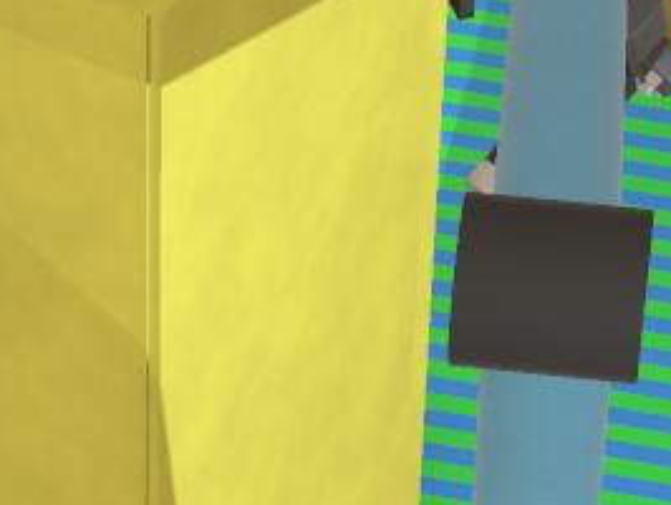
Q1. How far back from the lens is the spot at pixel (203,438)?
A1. Close to 2.3 m.

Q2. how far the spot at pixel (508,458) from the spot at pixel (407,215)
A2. The distance is about 0.51 m.

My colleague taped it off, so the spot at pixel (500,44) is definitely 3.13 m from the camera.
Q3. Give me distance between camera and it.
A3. The camera is 3.13 m from the spot at pixel (500,44).

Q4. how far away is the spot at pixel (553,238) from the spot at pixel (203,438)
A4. I get 0.44 m.

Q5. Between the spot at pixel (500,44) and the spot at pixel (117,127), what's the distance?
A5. I get 1.1 m.

